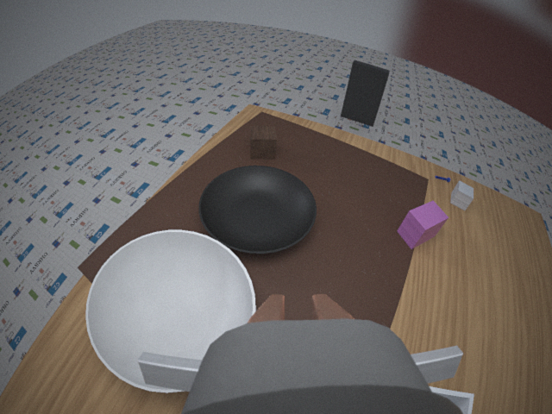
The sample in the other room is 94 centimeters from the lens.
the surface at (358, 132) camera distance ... 198 centimeters.
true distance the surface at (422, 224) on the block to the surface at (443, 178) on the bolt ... 23.7 centimeters.
